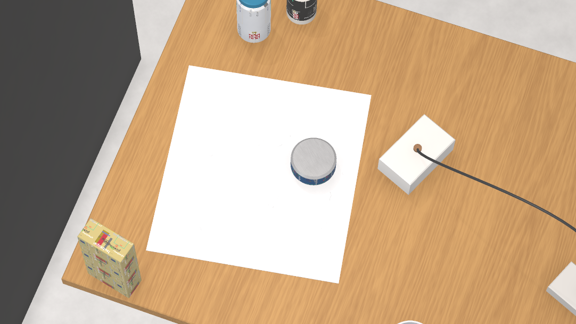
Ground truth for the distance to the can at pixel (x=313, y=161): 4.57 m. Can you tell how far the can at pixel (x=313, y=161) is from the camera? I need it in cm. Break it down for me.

Distance from the camera = 457.0 cm (as stated)
Answer: 457.0 cm
